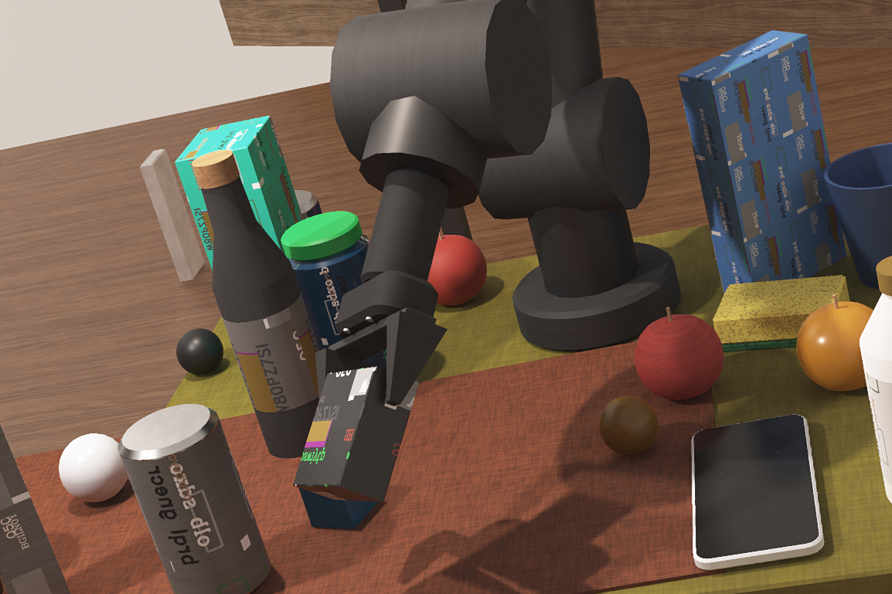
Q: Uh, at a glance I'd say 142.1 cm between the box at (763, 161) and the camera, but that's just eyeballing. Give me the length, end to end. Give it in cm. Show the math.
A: Depth: about 131.5 cm
Edge pixels: (740, 45), (787, 279)
Size in the image = sqrt((787 - 740)^2 + (279 - 45)^2) = 239 px
Focal length: about 1720 px
Physical size = depth * size in the image / focal length = 131.5 * 239 / 1720 = 18.3 cm
